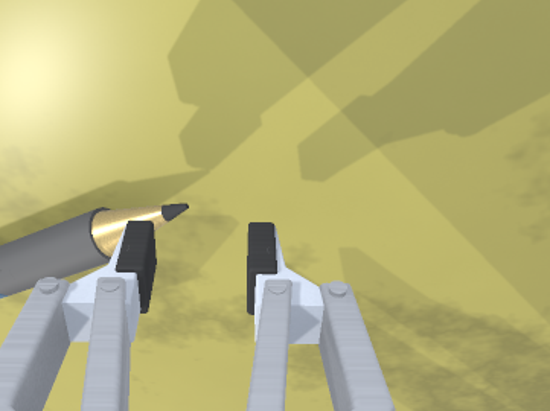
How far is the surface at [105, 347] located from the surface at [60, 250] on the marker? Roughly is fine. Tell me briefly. Straight line: 3 inches.
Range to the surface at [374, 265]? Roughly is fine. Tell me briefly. Somewhere near 9 inches.
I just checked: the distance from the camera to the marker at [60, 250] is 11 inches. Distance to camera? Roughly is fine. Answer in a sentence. The answer is 11 inches.
